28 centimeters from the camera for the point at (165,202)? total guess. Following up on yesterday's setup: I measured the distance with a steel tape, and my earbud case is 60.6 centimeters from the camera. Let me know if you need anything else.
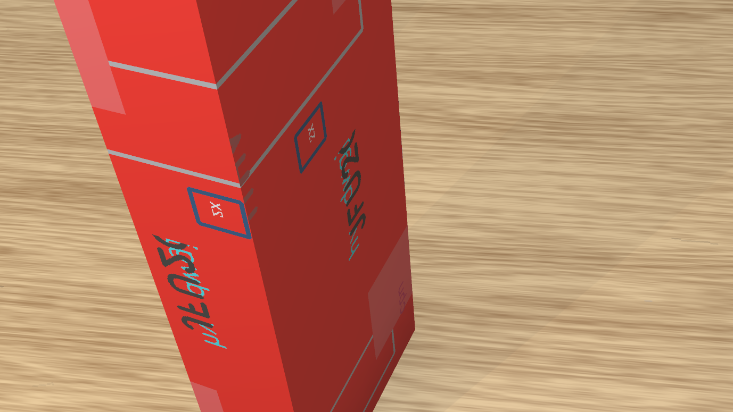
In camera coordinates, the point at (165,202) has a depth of 22.2 centimeters.
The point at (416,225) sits 40.2 centimeters from the camera.
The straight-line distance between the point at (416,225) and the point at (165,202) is 19.3 centimeters.
